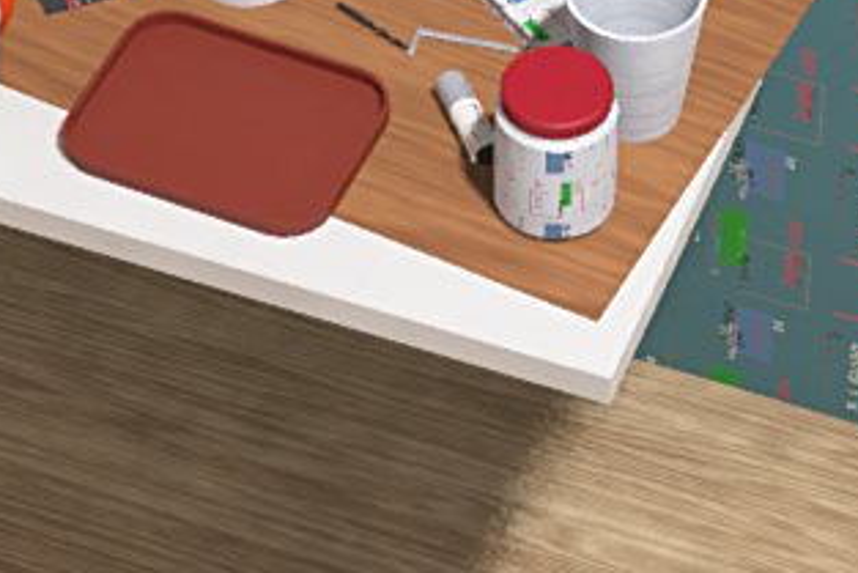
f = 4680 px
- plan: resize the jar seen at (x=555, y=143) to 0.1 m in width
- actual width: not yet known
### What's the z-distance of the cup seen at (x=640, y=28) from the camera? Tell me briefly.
Roughly 3.07 m from the viewpoint.

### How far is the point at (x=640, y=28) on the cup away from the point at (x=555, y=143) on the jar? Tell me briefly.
Estimated: 0.17 m.

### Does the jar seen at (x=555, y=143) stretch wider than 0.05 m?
Yes

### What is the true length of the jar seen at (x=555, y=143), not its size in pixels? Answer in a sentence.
It's 0.12 m long.

